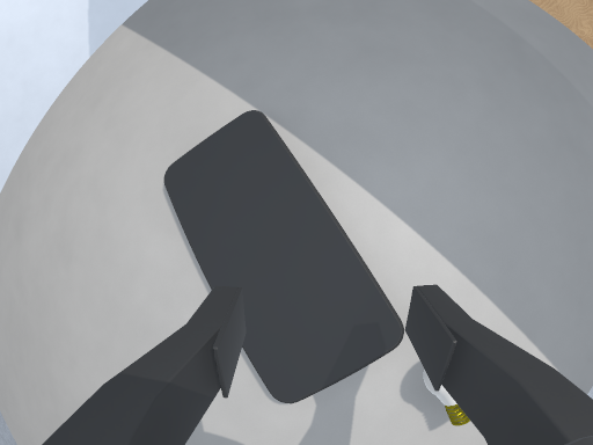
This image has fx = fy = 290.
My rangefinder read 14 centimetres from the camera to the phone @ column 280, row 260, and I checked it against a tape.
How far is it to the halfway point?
7 centimetres

